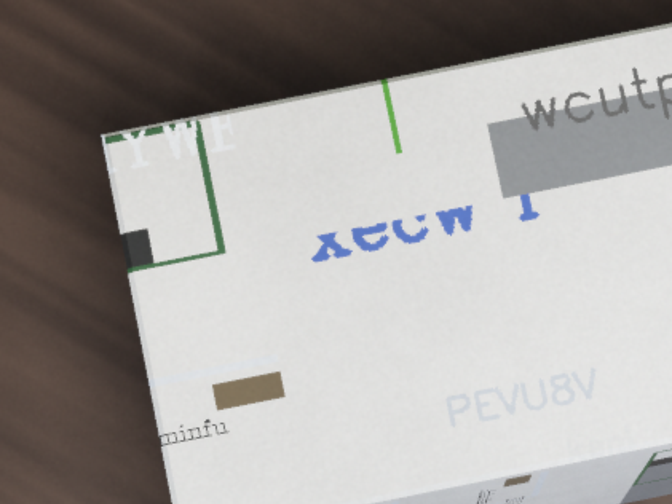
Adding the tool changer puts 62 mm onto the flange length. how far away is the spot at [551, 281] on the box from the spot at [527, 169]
17 mm
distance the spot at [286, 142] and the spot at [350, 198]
12 mm
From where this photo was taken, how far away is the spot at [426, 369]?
502 mm
